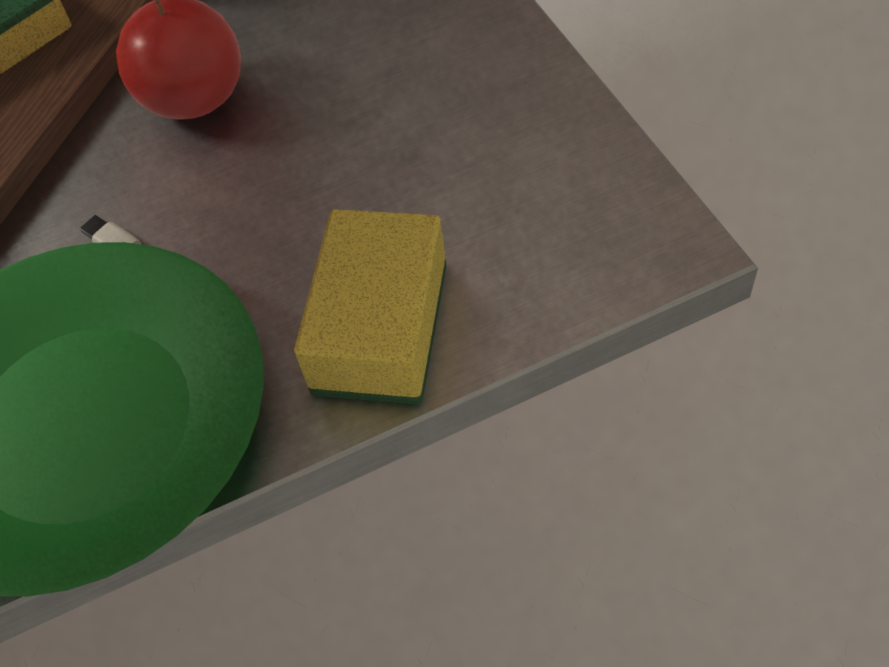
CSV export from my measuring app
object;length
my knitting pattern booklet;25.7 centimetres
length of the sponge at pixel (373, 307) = 9.4 centimetres
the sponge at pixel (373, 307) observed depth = 49 centimetres
